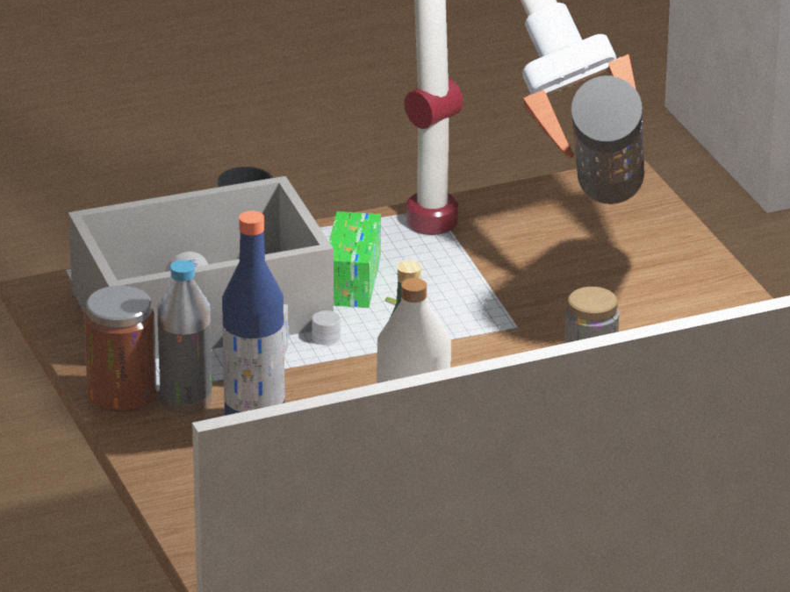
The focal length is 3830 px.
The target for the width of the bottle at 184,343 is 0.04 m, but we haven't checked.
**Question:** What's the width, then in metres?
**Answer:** 0.06

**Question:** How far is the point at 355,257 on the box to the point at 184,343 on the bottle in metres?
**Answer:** 0.34

